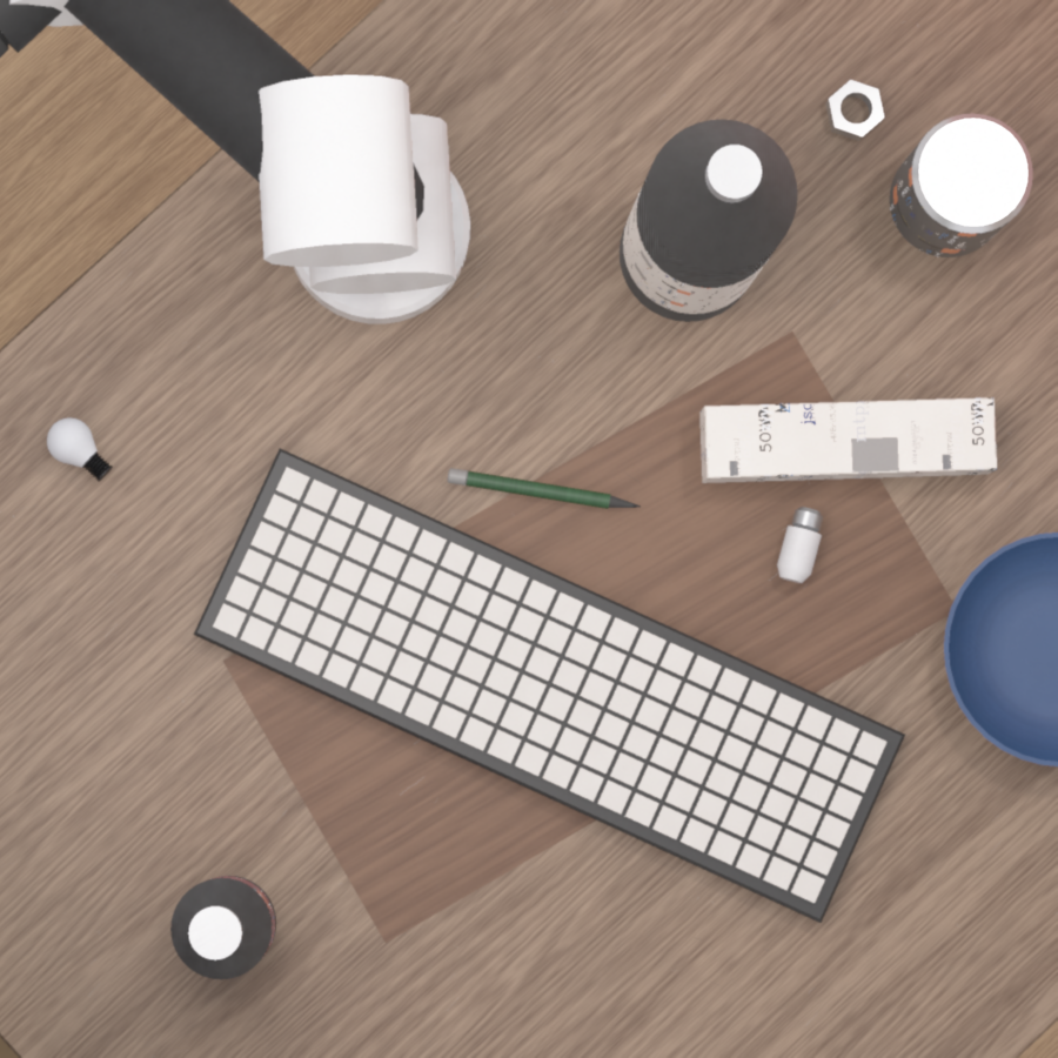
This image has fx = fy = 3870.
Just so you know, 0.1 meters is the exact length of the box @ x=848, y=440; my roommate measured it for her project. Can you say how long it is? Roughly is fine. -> 0.1 meters
